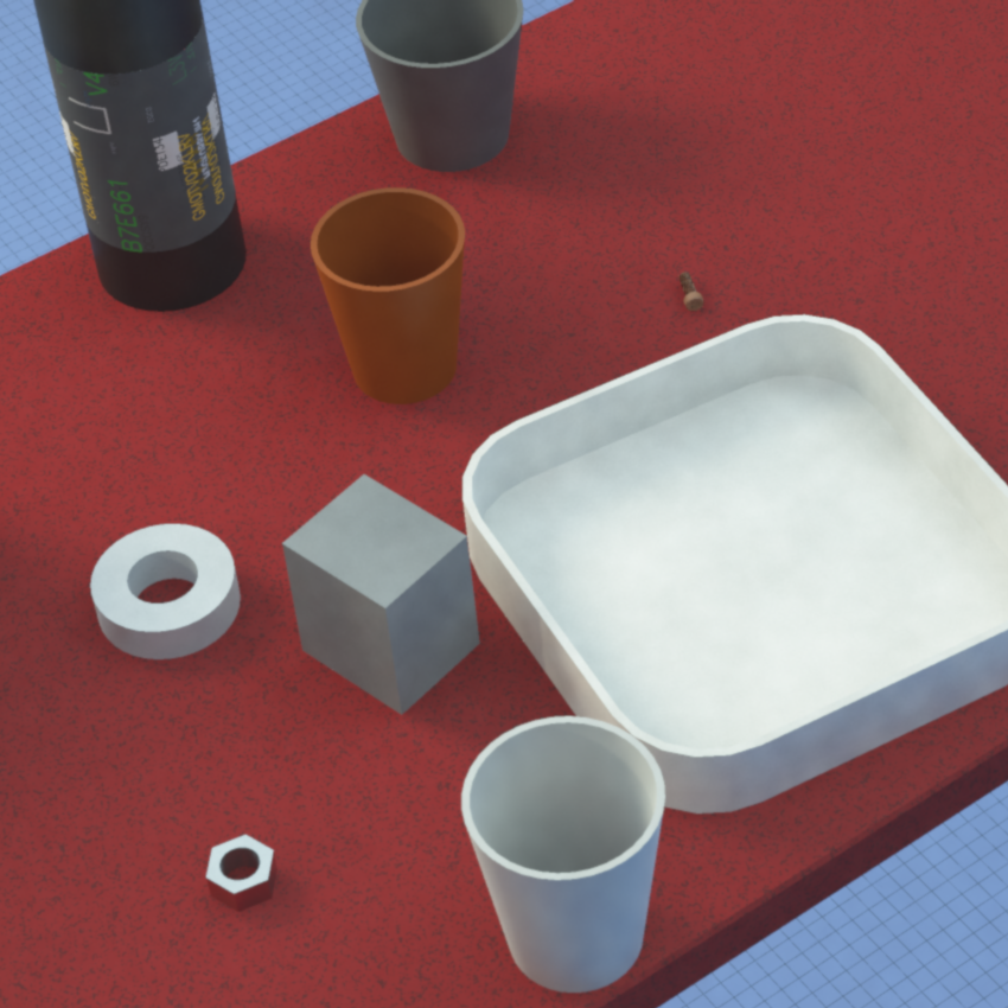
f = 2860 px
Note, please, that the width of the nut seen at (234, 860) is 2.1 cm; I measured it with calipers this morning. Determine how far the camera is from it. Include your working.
Actual size = 2.1 cm (your figure)
Edge pixels: (209, 886), (275, 860)
Size in pixels = √((275 - 209)² + (886 - 860)²) = 71 px
Distance from the camera = focal length · actual size / size in pixels = 2860 · 2.1 / 71 = 84.6 cm
